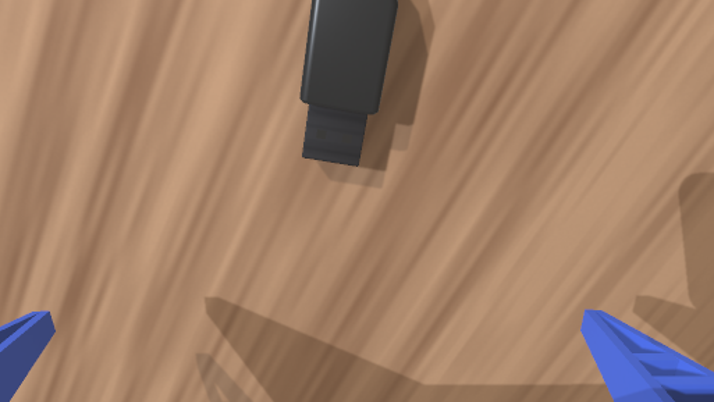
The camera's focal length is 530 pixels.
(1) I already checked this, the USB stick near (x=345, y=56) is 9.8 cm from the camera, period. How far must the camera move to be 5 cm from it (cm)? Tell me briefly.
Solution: Going by the figure you gave, it's 4.8 cm.
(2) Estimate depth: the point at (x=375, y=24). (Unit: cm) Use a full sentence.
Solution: Along the camera's viewing axis, the point at (x=375, y=24) is 9.6 cm out.
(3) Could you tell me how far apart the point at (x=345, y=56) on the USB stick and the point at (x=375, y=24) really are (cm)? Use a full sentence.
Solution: In the real scene, the point at (x=345, y=56) on the USB stick and the point at (x=375, y=24) are separated by 0.8 cm, point to point.
